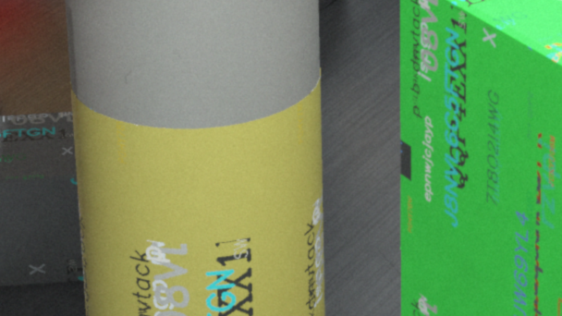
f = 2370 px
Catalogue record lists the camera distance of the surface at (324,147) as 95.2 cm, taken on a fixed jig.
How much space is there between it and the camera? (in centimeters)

That's 95.2 cm.

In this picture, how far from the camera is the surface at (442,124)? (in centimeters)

46 cm from the camera.

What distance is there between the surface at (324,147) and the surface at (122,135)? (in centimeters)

I get 29.9 cm.

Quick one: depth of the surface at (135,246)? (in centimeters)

That's 67.4 cm.

